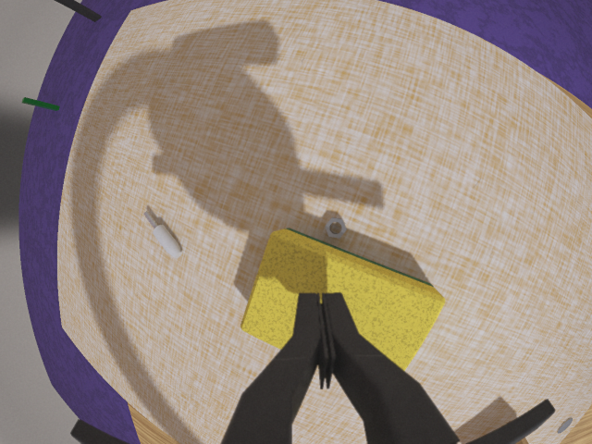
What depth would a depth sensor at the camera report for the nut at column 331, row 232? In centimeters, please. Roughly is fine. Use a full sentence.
The nut at column 331, row 232 has a depth from the camera of 12 centimetres.
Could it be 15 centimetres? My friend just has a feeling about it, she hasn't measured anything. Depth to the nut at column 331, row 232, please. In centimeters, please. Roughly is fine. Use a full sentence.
In camera coordinates, the nut at column 331, row 232 has a depth of 12 centimetres.
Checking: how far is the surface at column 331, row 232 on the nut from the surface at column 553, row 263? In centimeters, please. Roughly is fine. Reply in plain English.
Straight-line distance, the surface at column 331, row 232 on the nut to the surface at column 553, row 263: 15 centimetres.
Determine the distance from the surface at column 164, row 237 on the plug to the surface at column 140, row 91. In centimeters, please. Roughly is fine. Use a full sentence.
The distance from the surface at column 164, row 237 on the plug to the surface at column 140, row 91 is 13 centimetres.
